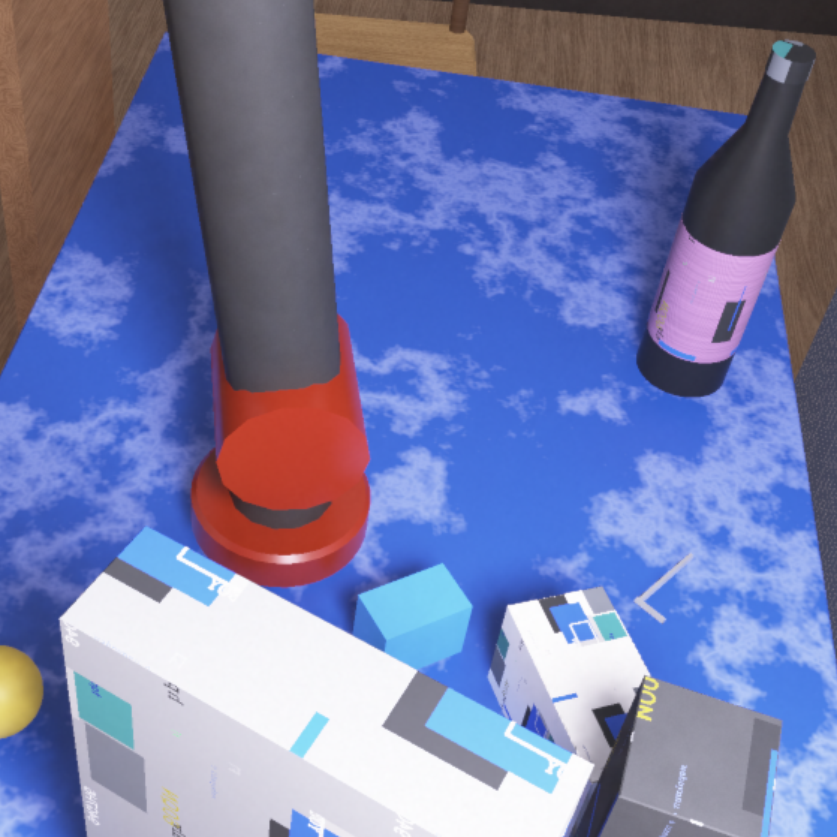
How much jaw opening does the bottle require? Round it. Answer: 7 centimetres.
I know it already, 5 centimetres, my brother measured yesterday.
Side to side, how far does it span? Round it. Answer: 5 centimetres.
